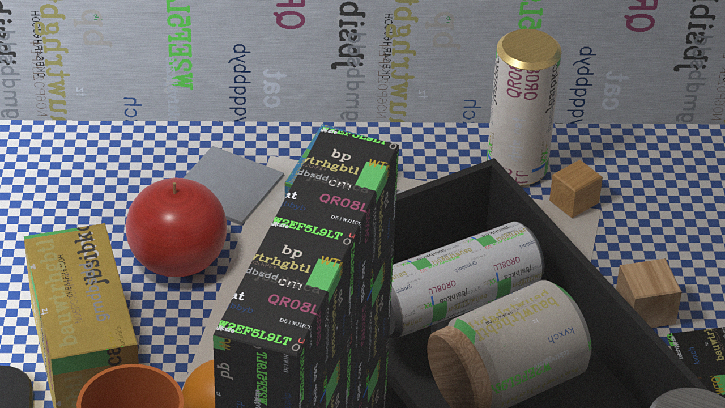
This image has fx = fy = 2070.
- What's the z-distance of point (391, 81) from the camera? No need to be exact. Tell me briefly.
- The distance between the lens and point (391, 81) is 2.1 metres.
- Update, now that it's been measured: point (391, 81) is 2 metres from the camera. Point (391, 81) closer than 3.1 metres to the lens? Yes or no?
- Yes
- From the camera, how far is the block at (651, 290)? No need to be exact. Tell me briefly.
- The block at (651, 290) has a depth from the camera of 1.6 metres.
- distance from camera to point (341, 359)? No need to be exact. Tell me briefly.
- Point (341, 359) is at a depth of 1.3 metres.
